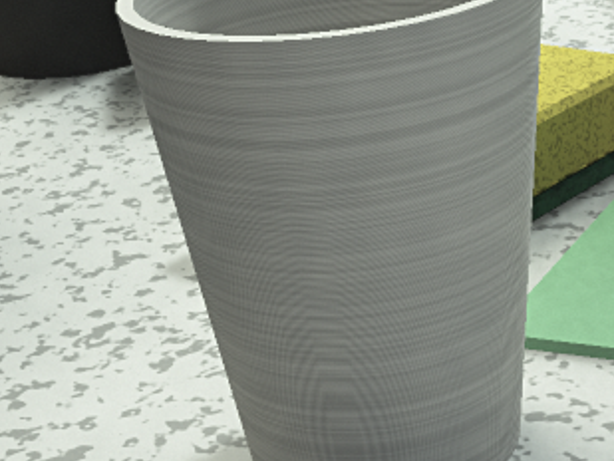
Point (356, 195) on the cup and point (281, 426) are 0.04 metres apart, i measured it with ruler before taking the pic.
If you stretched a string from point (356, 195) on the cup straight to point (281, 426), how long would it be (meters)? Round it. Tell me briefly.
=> I get 0.04 metres.
